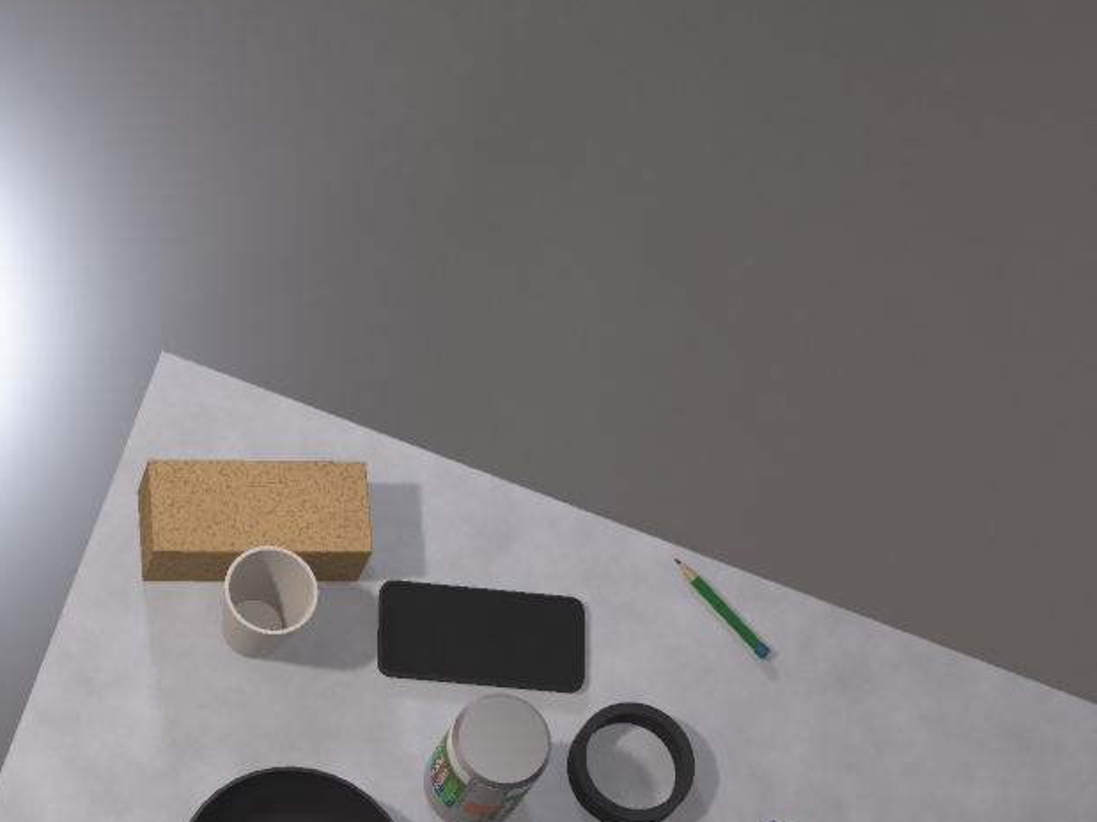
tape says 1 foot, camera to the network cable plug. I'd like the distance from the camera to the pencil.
9 feet
